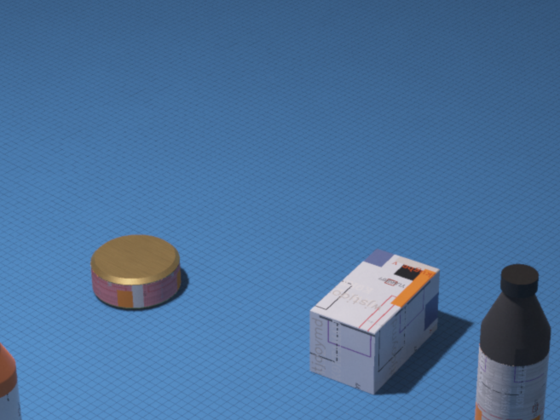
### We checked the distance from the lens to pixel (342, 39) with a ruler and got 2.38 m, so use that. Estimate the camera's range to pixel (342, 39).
2.38 m

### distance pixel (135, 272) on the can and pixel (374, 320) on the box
0.28 m

